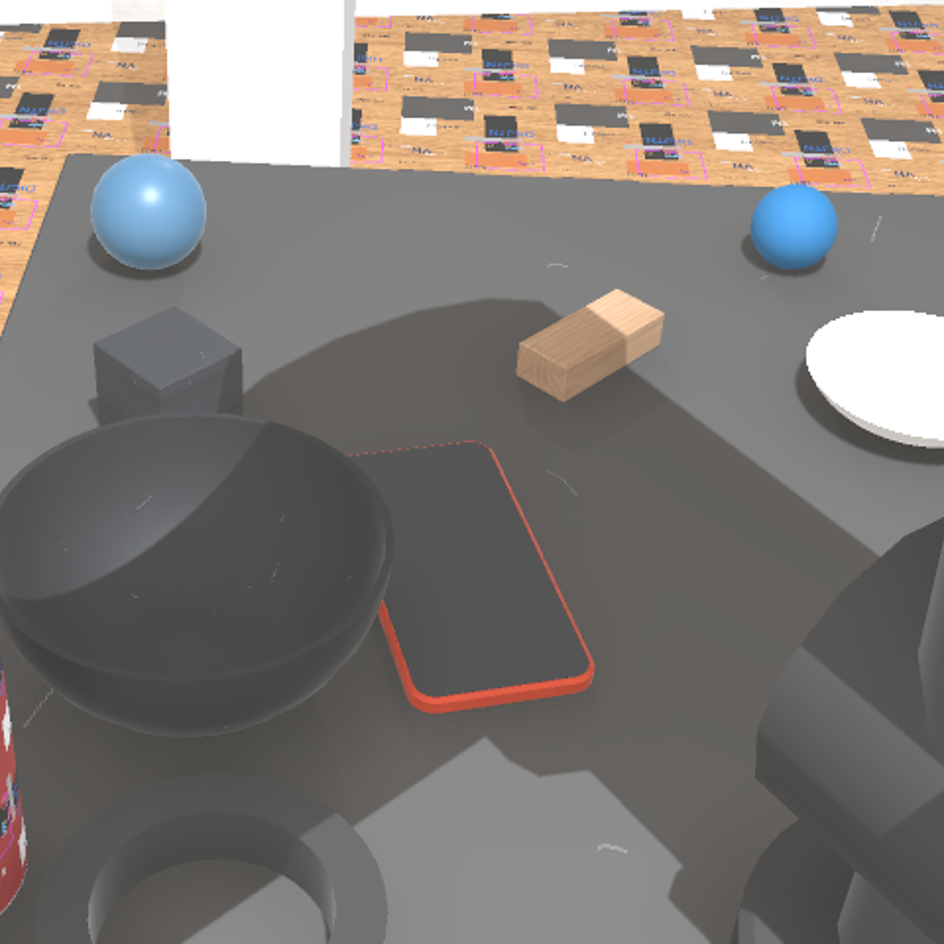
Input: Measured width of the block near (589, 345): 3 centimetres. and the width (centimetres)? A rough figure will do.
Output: 3 centimetres
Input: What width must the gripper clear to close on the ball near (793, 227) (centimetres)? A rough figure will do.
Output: 4 centimetres
